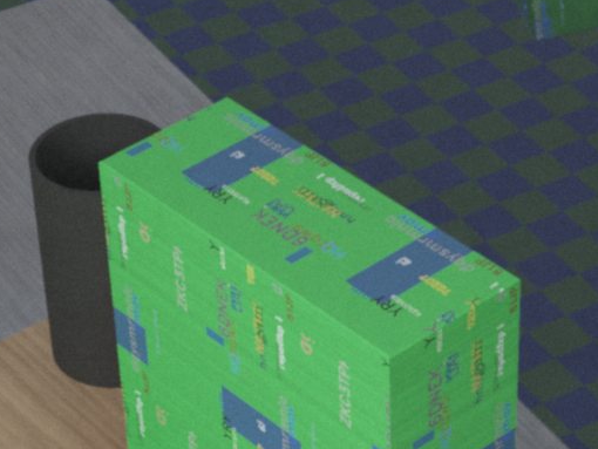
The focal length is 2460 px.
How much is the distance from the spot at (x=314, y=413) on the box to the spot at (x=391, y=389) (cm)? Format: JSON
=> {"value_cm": 5.5}
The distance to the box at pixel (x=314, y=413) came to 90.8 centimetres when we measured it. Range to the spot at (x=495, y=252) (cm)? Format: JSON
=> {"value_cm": 271.3}
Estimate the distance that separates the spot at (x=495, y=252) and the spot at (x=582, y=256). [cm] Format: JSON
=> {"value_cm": 9.6}
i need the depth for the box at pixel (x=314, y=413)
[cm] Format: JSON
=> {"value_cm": 90.8}
